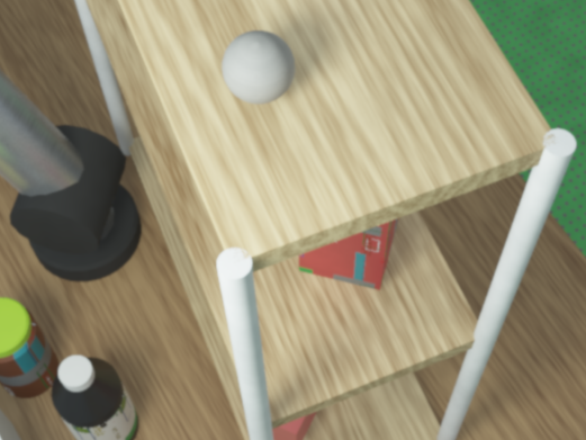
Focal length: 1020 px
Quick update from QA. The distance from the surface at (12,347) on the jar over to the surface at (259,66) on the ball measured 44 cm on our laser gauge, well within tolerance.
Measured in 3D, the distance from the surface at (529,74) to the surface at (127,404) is 112.7 cm.
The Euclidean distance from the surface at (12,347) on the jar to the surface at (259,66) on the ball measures 44 cm.
